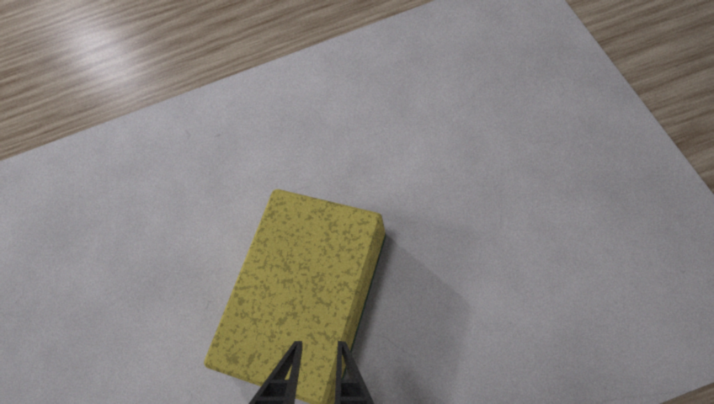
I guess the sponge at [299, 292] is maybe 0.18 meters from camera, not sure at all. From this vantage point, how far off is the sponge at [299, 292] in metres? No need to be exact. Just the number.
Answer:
0.25
